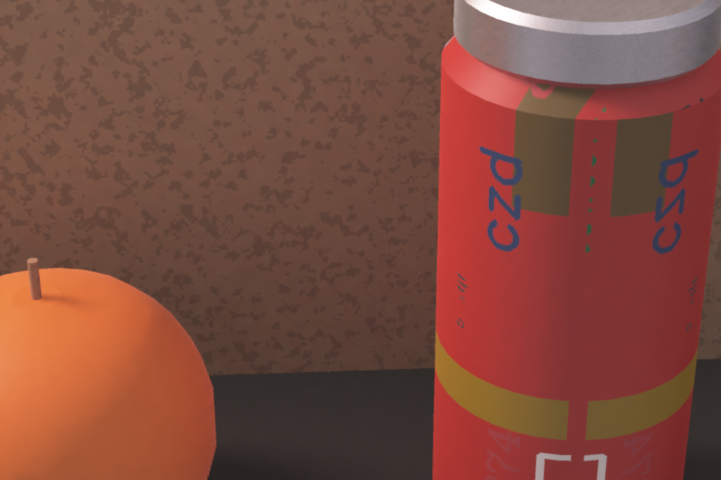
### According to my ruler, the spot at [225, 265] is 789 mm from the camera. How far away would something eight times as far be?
6312 mm.

